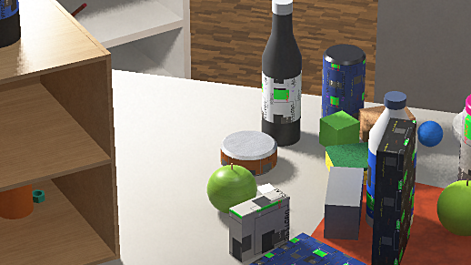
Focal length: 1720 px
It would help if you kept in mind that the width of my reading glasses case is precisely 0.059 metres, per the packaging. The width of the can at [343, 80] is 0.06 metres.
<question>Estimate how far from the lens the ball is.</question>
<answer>around 2.39 metres</answer>
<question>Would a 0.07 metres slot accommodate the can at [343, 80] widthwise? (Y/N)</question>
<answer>Y</answer>
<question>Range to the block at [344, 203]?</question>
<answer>around 2.18 metres</answer>
